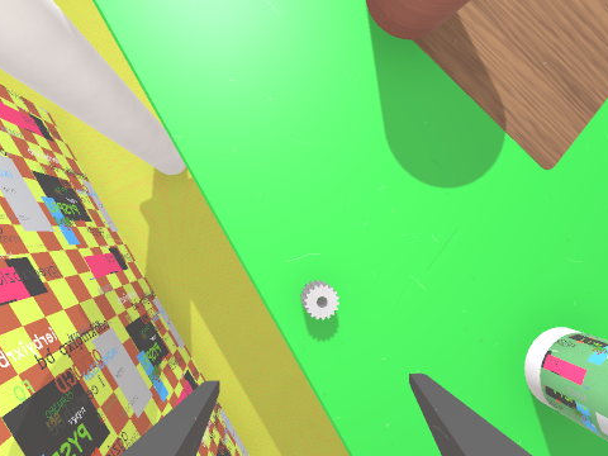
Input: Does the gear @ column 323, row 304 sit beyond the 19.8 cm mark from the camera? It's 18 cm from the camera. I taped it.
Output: No.
